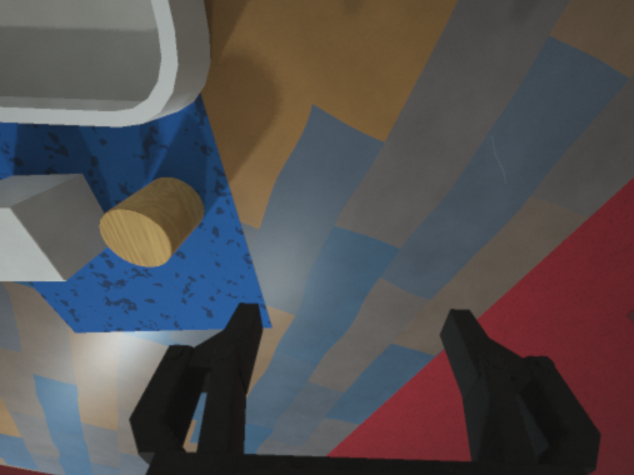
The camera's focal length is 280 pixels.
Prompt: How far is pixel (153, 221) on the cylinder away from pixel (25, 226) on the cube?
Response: 7.5 cm

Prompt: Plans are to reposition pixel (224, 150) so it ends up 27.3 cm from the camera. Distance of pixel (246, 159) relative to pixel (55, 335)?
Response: 31.3 cm

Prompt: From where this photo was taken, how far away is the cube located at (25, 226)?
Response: 17.1 cm

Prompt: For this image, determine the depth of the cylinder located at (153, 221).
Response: 16.6 cm

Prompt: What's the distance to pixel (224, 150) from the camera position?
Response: 19.2 cm

